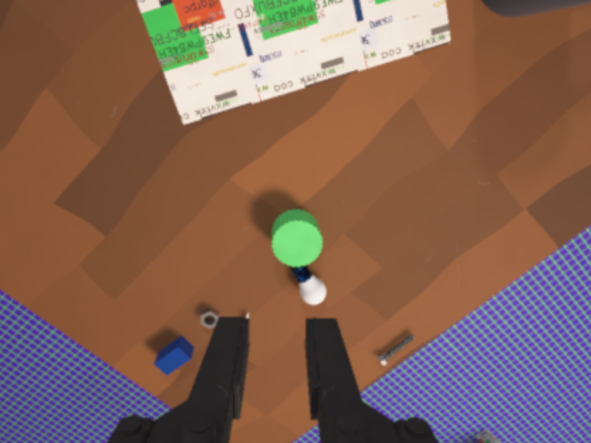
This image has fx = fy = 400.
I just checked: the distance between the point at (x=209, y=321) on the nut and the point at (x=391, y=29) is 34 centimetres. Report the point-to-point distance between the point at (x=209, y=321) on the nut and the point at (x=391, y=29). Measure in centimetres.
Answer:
I get 34 centimetres.
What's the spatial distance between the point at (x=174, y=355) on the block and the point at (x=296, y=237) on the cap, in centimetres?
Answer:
It comes to 19 centimetres.
